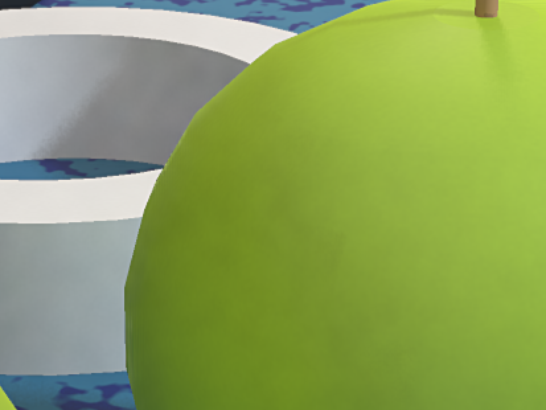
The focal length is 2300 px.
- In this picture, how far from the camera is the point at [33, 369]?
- 33.8 centimetres
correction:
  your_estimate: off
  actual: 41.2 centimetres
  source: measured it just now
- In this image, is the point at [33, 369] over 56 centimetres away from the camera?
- no
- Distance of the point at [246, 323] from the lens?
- 28.7 centimetres
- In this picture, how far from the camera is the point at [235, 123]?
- 30.2 centimetres
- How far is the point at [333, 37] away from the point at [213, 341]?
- 4.5 centimetres
